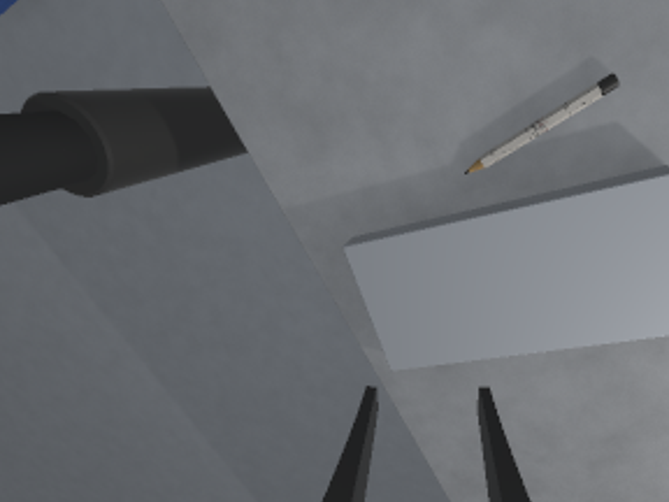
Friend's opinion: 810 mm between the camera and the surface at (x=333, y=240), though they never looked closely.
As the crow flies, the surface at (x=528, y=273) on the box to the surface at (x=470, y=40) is 176 mm.
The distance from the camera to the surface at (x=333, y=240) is 394 mm.
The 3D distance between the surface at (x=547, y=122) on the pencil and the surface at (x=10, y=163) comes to 384 mm.
